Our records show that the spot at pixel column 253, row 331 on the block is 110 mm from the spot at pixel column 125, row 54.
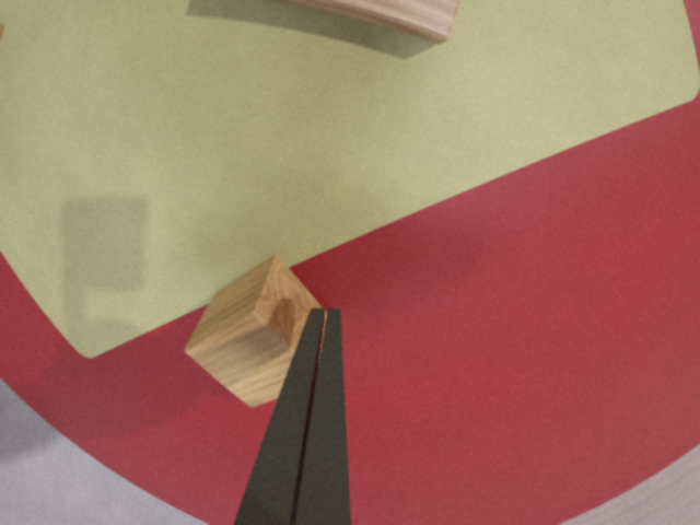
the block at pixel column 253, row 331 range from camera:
103 mm
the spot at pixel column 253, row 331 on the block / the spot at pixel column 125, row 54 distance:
110 mm
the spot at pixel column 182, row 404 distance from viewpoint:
185 mm
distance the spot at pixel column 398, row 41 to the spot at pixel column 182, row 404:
217 mm
